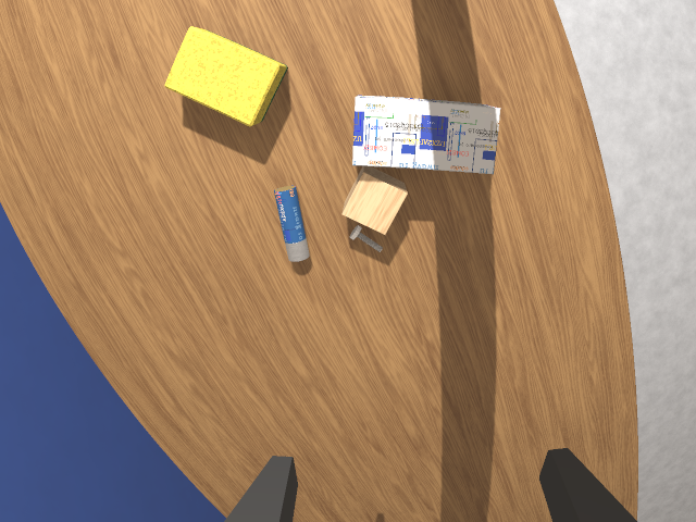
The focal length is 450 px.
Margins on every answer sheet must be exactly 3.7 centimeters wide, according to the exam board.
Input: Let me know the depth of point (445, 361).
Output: Point (445, 361) is at a depth of 49.4 centimeters.
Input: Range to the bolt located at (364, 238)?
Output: The camera sees the bolt located at (364, 238) at a depth of 43.3 centimeters.
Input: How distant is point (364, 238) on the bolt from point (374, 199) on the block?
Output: A string stretched from point (374, 199) on the block to point (364, 238) on the bolt would measure 5.8 centimeters.
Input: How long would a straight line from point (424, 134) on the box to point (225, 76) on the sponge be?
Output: The direct distance between point (424, 134) on the box and point (225, 76) on the sponge works out to 17.2 centimeters.
